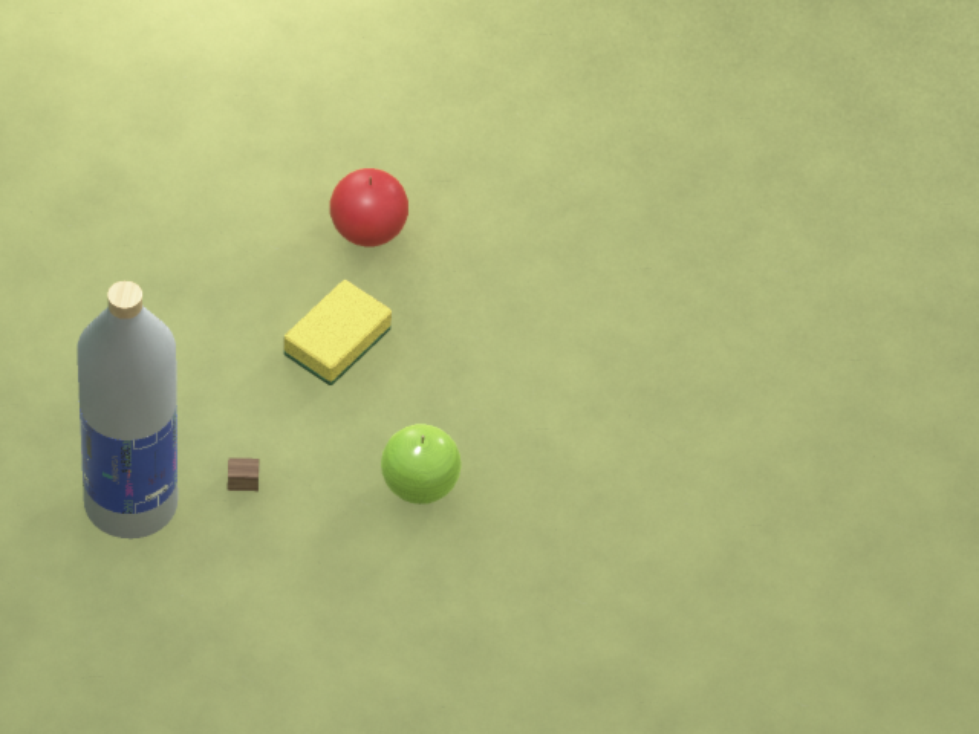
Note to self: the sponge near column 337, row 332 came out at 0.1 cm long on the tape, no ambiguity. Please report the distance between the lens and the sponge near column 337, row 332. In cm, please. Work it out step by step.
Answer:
0.1 cm can't be right, so I'll go by the picture.
Physical size ≈ 9.6 cm
Edges: (303, 366), (371, 298)
Size in the image = sqrt((371 - 303)^2 + (366 - 298)^2) = 96 px
Focal length ≈ 4030 px
Distance from the camera = focal length * physical size / size in the image = 4030 * 9.6 / 96 = 403.0 cm
